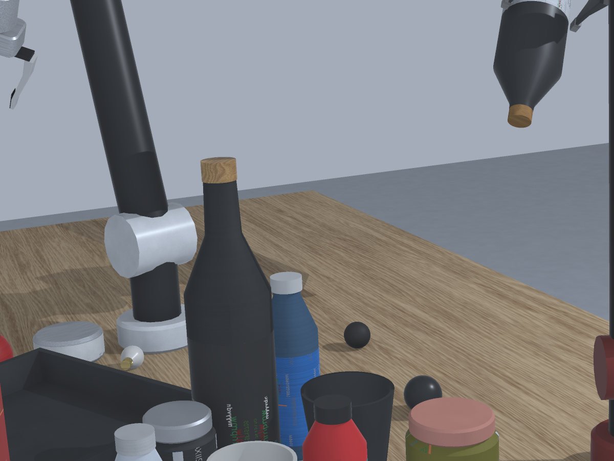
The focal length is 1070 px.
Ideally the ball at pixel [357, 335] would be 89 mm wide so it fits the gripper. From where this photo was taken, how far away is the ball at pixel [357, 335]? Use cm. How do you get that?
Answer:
Actual size ≈ 3.2 cm
Edges: (344, 334), (370, 334)
Size in the image = 370 − 344 = 26 px
Distance from the camera = focal length × actual size / size in the image = 1070 × 3.2 / 26 = 131.7 cm
